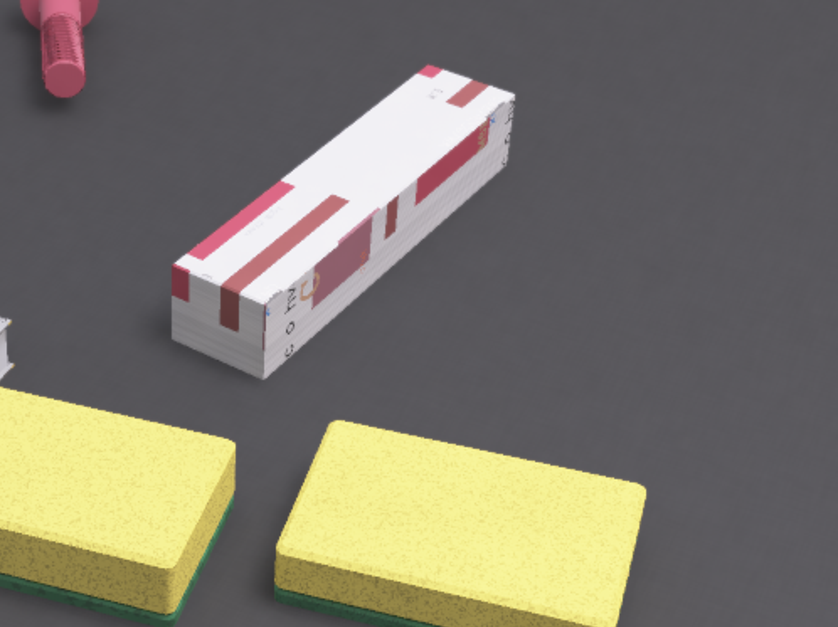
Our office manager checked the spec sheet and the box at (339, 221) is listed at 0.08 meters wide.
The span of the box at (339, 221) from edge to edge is 0.08 meters.
